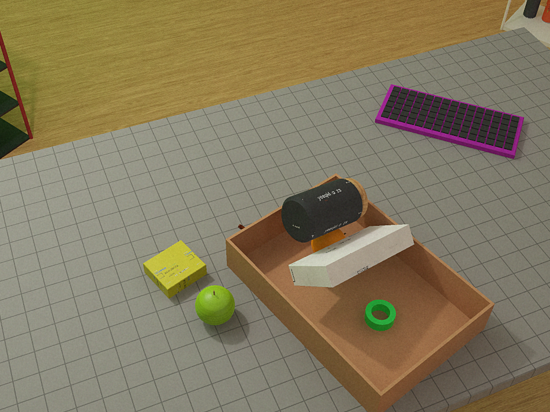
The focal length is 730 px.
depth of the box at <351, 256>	115.9 cm.
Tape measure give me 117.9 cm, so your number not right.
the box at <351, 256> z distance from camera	117.9 cm.
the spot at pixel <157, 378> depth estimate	117.8 cm.
